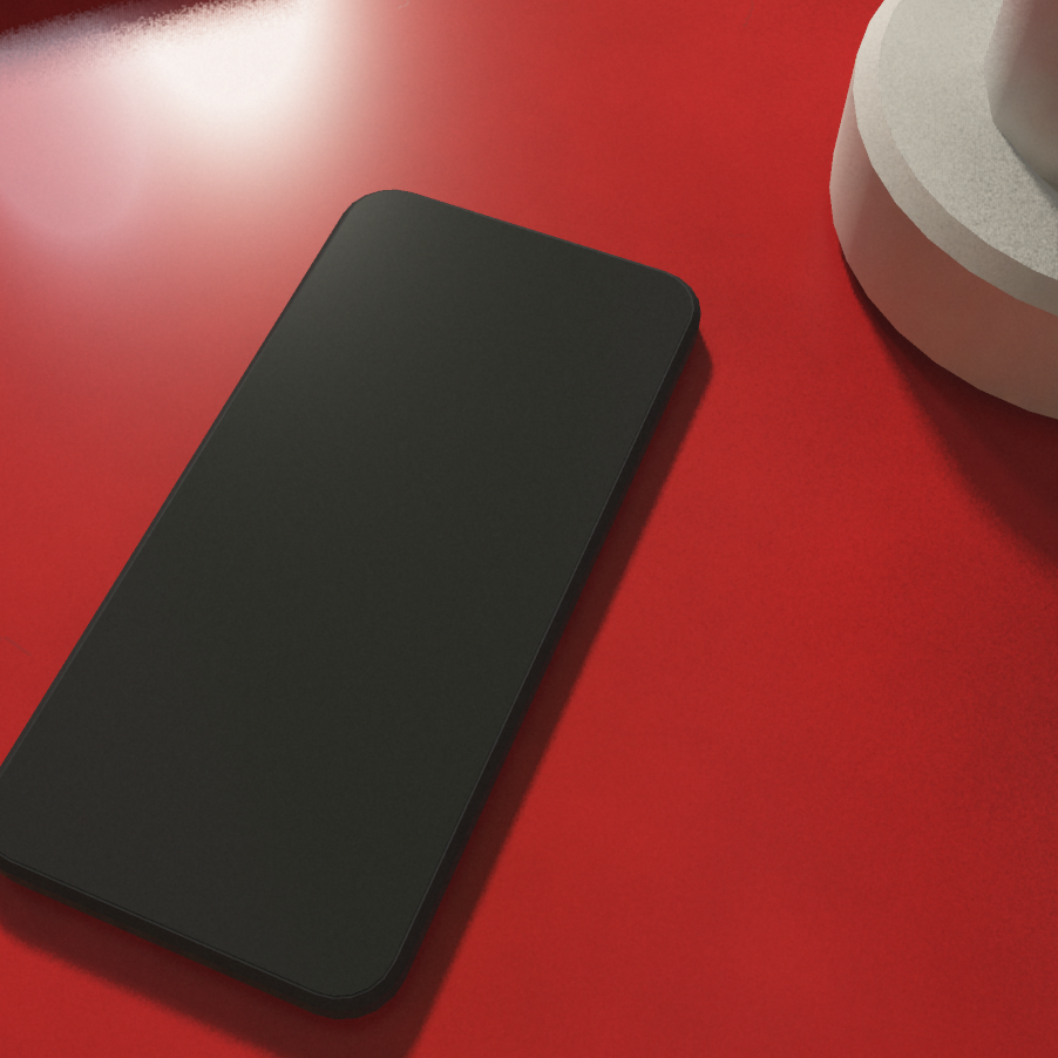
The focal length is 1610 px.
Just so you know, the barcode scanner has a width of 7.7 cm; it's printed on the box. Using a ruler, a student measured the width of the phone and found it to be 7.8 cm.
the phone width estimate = 7.8 cm
